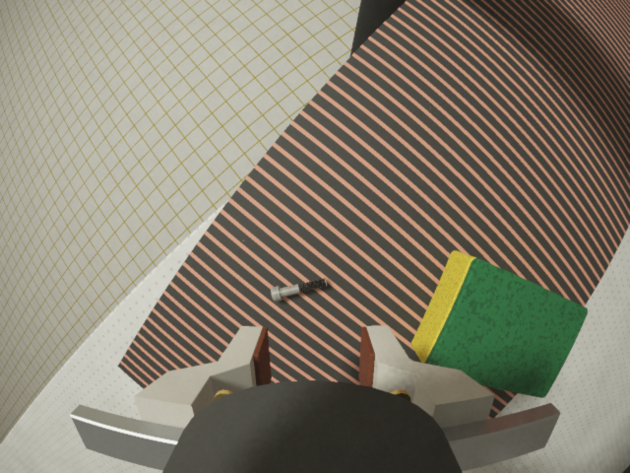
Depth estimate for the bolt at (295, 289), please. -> approx. 7.7 inches
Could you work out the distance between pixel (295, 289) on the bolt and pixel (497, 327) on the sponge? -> approx. 5 inches
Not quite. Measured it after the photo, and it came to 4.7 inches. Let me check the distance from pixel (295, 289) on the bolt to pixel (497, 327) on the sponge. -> 4.7 inches
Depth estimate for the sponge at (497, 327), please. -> approx. 6.2 inches
